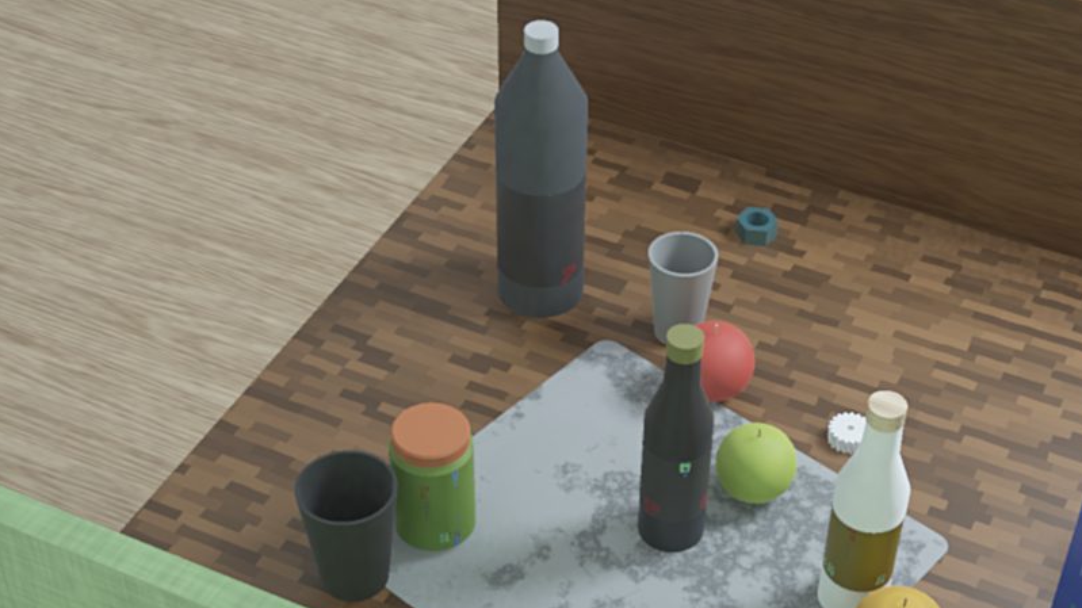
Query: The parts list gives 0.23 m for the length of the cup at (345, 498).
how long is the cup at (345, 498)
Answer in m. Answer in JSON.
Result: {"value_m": 0.23}
